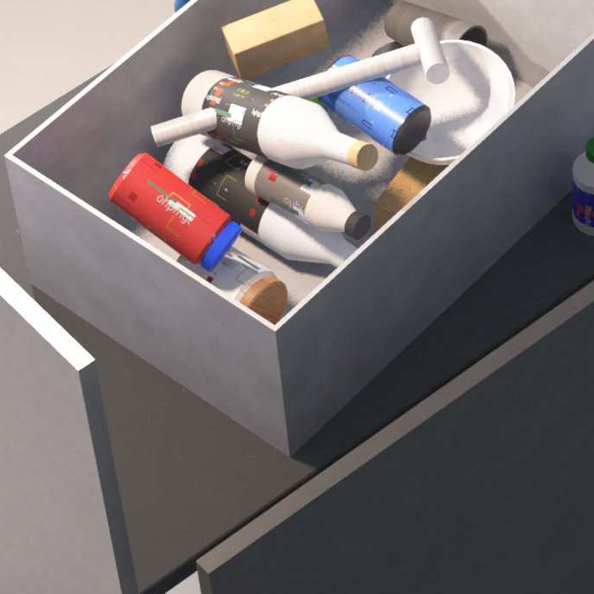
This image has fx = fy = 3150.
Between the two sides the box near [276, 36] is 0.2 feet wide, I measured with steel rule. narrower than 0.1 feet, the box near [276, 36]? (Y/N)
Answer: N
